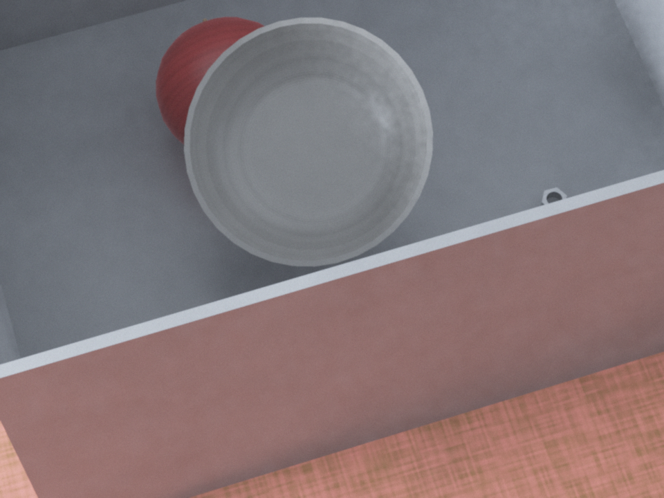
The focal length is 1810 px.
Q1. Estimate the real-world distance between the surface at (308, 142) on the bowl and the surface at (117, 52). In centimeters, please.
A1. 15.8

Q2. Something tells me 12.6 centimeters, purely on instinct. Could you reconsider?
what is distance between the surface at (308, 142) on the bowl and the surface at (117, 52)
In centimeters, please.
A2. 15.8

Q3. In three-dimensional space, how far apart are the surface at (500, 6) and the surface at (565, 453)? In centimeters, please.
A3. 27.8

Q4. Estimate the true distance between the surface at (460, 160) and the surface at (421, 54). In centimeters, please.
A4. 7.3

